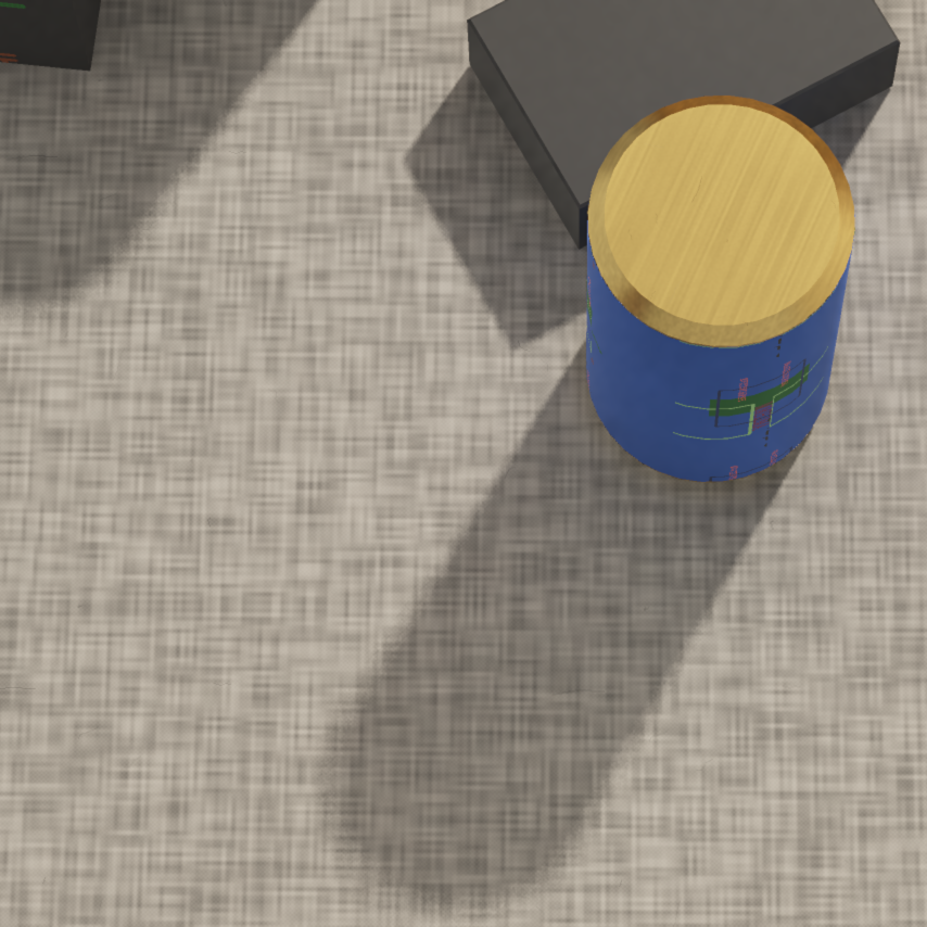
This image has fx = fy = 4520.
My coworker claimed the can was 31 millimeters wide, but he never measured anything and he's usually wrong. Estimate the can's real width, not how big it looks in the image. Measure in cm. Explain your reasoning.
Depth: about 112.1 cm
Endpoints: (587, 267), (842, 310)
Size in pixels = sqrt((842 - 587)^2 + (310 - 267)^2) = 259 px
Real size = depth * size in pixels / focal length = 112.1 * 259 / 4520 = 6.4 cm
